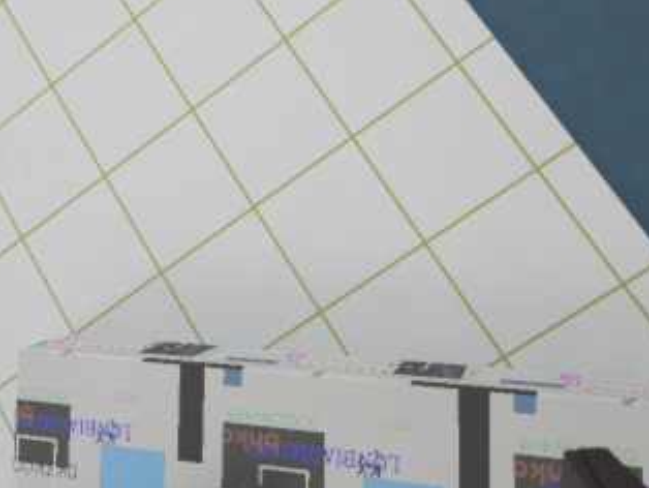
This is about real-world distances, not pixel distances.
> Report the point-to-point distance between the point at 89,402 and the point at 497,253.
Approx. 0.164 metres
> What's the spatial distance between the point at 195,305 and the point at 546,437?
Approx. 0.147 metres
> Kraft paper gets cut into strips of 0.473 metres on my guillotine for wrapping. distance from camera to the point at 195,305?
Approx. 0.358 metres
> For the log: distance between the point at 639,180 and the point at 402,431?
Approx. 0.125 metres
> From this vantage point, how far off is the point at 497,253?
Approx. 0.328 metres
